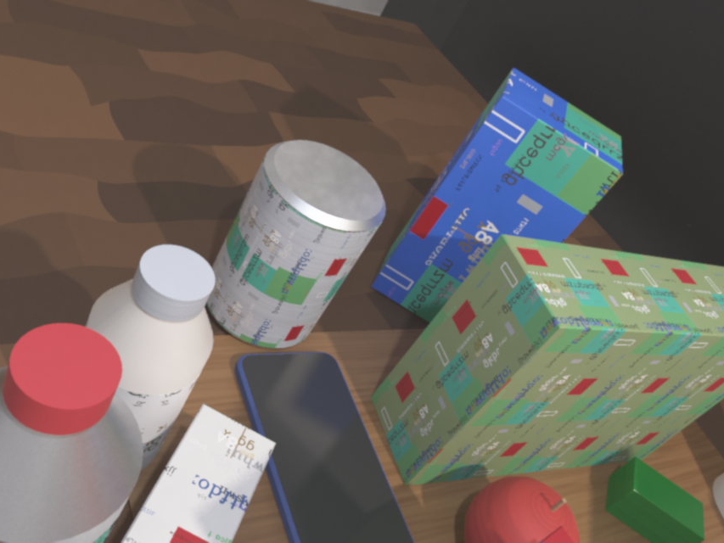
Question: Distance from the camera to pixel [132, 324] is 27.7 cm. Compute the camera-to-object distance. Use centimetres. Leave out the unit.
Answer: 27.7

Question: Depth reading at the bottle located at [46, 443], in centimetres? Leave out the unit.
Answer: 20

